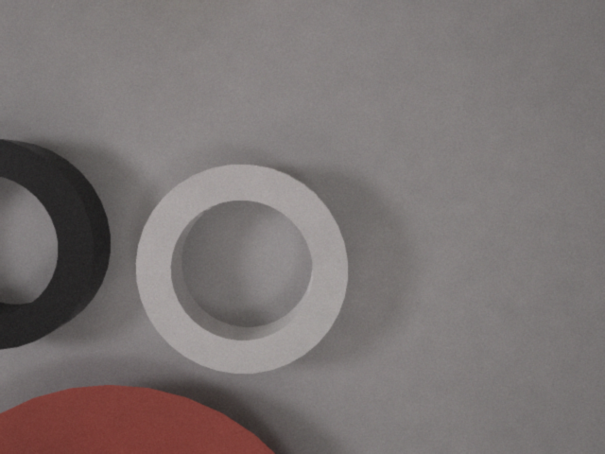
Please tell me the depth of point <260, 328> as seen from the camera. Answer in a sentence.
The camera sees point <260, 328> at a depth of 29.7 centimetres.
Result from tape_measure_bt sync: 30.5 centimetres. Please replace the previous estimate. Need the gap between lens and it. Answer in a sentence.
The distance from the camera to point <260, 328> is 30.5 centimetres.
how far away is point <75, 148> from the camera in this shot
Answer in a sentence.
Along the camera's viewing axis, point <75, 148> is 30.1 centimetres out.
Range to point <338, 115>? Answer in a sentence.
Seen from the camera, point <338, 115> lies at a depth of 29.7 centimetres.
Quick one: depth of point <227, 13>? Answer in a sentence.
The range from the camera to point <227, 13> is 29.2 centimetres.
